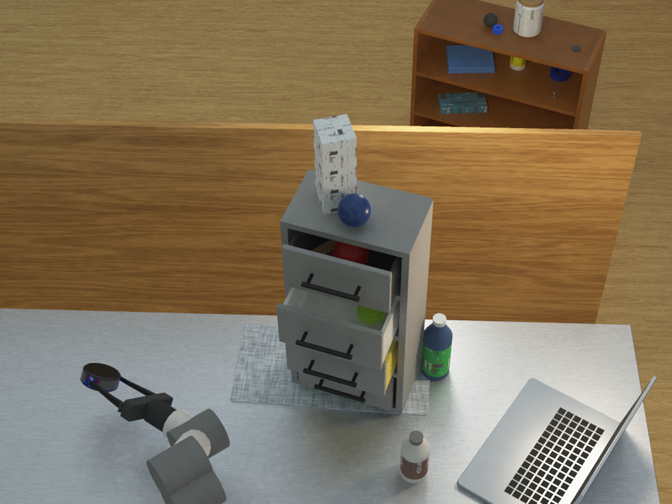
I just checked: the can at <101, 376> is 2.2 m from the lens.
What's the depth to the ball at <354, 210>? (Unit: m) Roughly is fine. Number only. 1.9
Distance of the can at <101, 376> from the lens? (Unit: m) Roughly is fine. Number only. 2.2
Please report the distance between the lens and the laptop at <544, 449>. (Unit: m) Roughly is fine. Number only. 2.2
